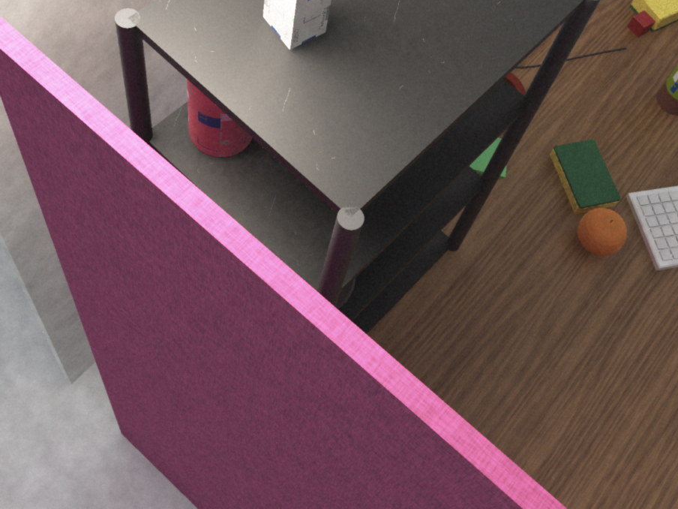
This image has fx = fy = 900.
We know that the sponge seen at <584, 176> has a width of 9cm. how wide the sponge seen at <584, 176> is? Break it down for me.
True span = 9.0 cm (your figure)
No estimate is needed, so the answer is 9.0 cm.
